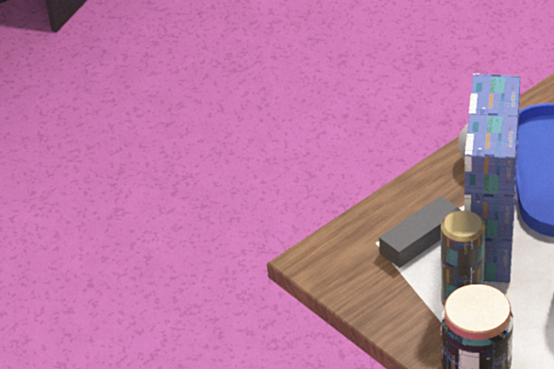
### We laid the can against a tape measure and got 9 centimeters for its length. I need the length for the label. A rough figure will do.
It's 9 centimeters long.

